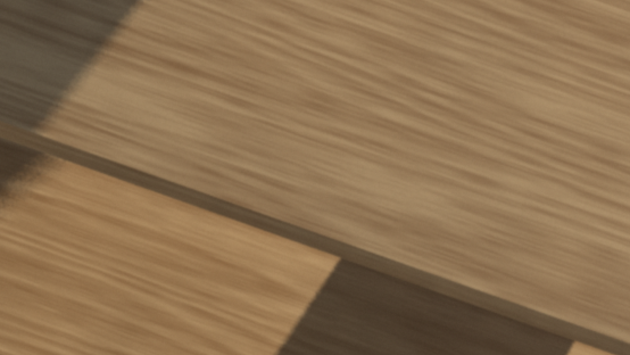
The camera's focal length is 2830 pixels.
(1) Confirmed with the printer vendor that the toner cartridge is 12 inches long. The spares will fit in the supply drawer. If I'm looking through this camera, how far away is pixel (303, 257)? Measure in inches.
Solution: 34.9
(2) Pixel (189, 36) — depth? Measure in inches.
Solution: 28
